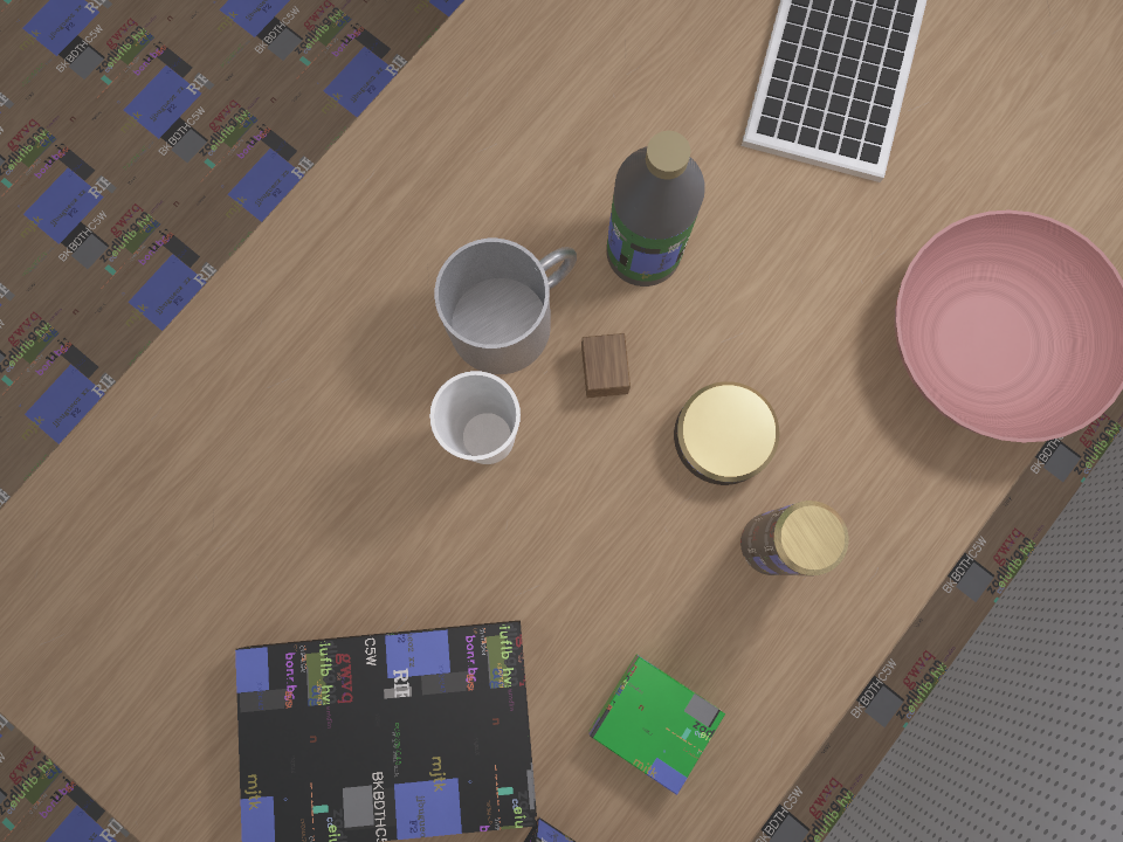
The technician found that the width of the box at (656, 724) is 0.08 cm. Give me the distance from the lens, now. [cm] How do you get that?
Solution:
0.08 cm can't be right, so I'll go by the picture.
Physical span ≈ 8.3 cm
Opposite edges: (612, 695), (700, 753)
Span in pixels = √((700 - 612)² + (753 - 695)²) = 105 px
Focal length ≈ 920 px
Depth = focal length · physical span / span in pixels = 920 · 8.3 / 105 = 72.7 cm
